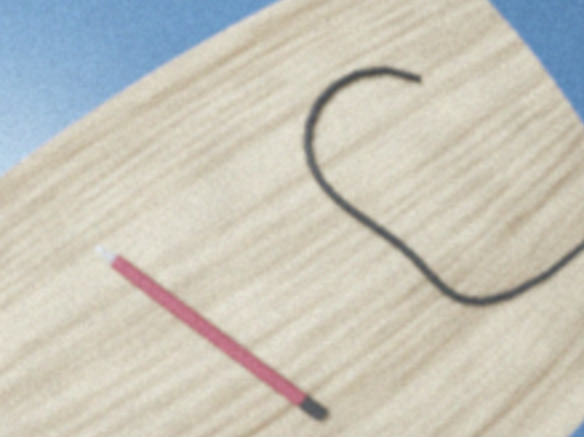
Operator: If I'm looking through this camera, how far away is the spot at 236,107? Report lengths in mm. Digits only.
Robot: 250
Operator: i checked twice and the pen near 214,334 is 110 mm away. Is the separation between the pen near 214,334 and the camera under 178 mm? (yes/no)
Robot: yes
